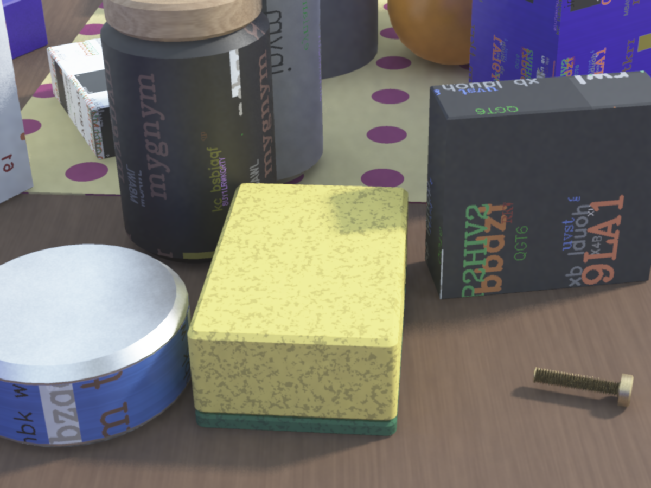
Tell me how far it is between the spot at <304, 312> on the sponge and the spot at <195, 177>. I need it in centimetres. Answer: 10.1
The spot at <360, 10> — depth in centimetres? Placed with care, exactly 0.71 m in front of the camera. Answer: 71
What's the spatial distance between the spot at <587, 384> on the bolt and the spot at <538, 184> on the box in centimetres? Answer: 8.9
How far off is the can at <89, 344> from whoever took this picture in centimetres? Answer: 41.8
